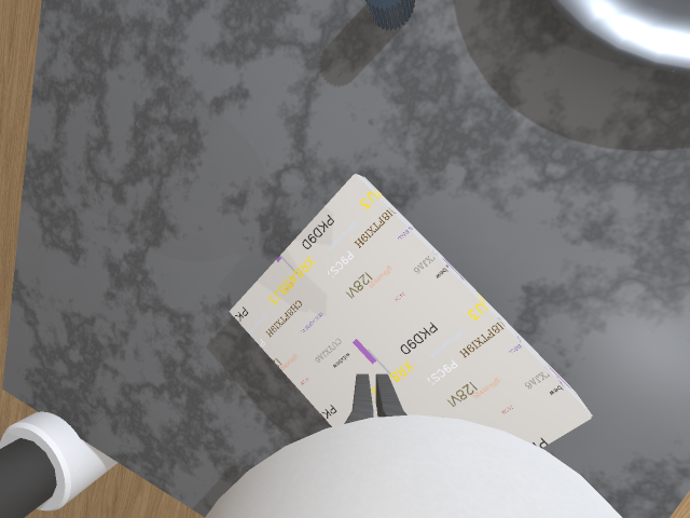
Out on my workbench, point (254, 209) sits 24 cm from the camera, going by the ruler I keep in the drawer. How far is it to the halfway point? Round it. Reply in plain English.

That comes to 12 cm.

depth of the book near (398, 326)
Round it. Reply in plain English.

20 cm.

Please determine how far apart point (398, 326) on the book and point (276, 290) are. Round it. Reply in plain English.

8 cm

